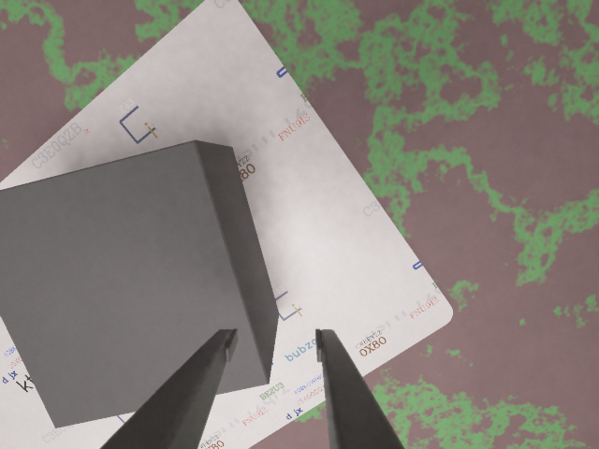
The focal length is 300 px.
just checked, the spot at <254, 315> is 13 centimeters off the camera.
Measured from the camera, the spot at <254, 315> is 13 centimeters away.
